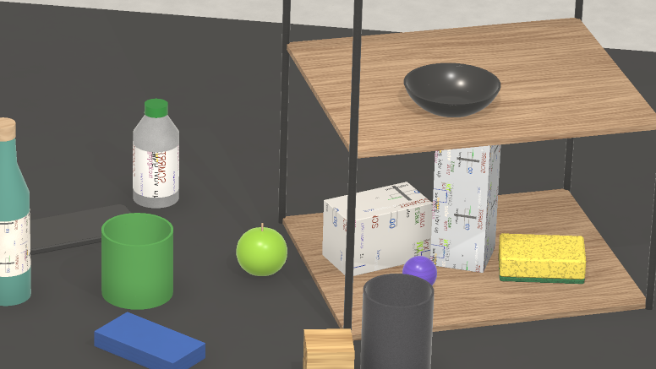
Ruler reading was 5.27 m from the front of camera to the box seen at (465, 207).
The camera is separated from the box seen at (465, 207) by 5.27 m.
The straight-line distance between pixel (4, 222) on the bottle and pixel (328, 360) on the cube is 0.56 m.
